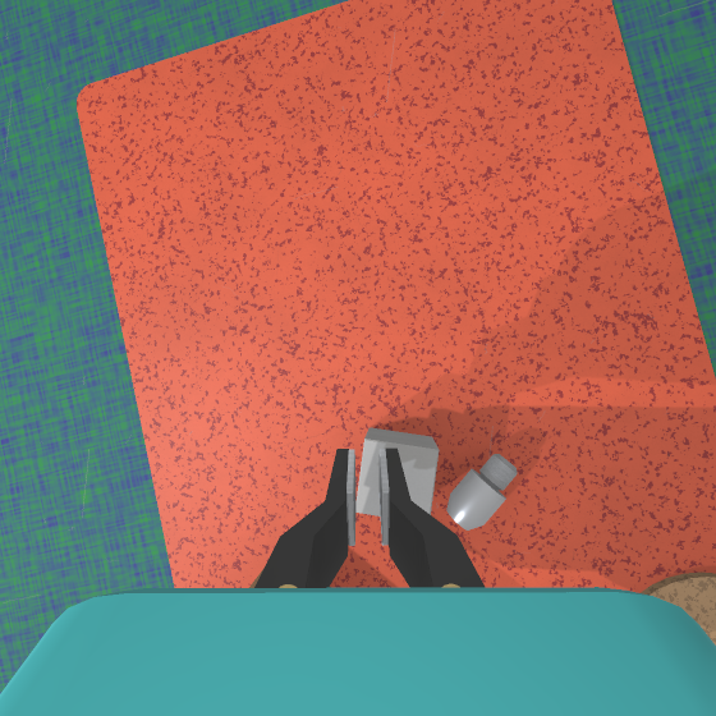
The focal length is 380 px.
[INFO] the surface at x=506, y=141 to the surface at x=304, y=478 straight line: 20 centimeters
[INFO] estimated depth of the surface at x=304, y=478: 20 centimeters
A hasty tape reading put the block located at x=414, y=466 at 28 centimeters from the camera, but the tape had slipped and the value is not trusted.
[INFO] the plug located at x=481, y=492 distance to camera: 17 centimeters
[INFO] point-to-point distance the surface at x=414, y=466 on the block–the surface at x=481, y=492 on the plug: 4 centimeters
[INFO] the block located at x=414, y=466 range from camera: 16 centimeters
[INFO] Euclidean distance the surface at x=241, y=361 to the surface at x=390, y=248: 10 centimeters
